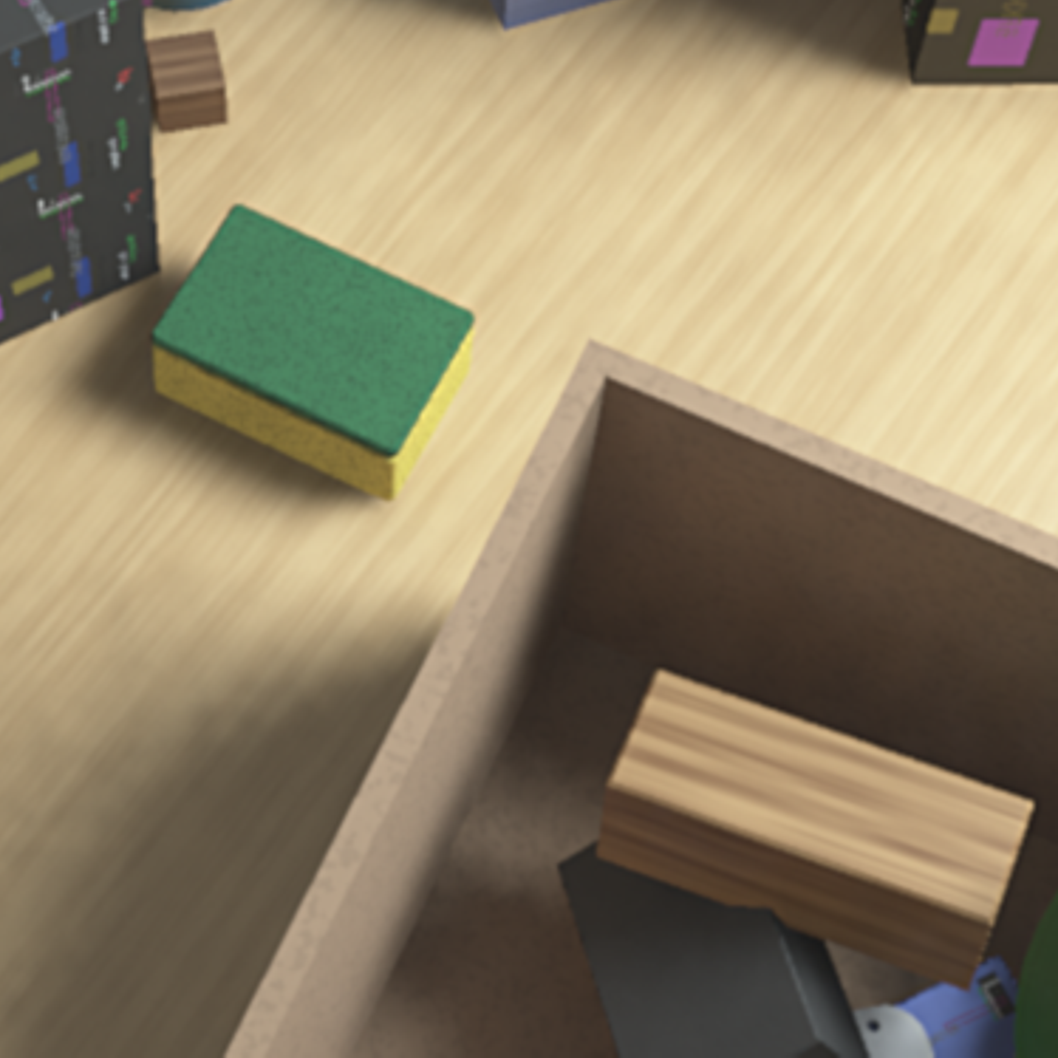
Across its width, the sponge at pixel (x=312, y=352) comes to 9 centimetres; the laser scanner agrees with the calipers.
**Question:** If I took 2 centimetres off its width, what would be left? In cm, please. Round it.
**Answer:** 7

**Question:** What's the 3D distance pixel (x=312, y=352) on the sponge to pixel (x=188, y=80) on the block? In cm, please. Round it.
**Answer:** 12

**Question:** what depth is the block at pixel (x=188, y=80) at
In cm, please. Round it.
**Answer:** 110

